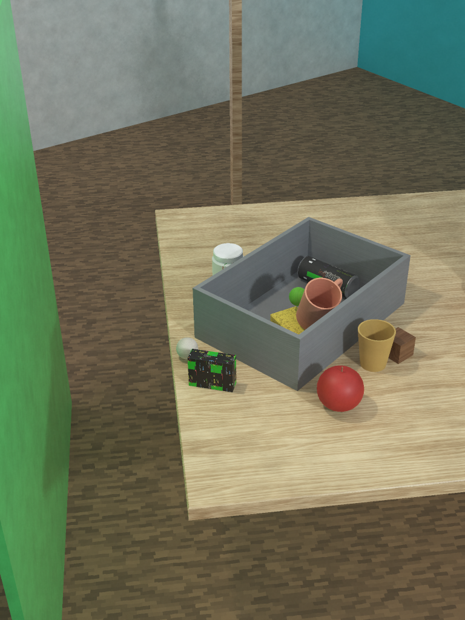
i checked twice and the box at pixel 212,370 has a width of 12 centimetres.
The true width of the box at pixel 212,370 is 12 centimetres.
